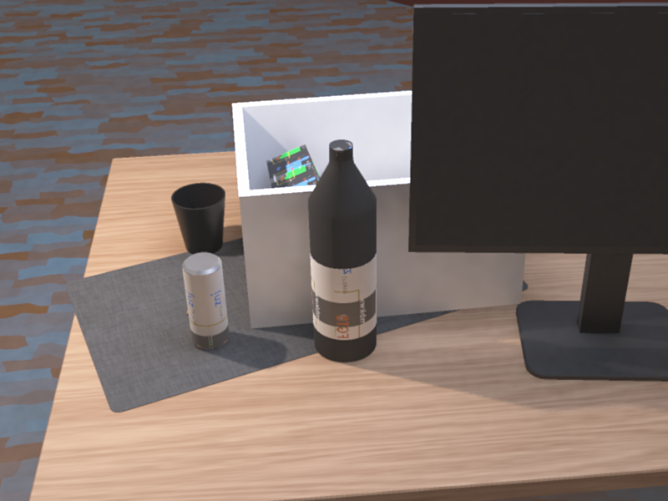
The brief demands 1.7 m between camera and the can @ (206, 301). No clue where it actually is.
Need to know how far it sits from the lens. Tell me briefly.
Estimated at 1.281 m.
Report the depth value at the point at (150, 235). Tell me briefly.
1.595 m from the camera.
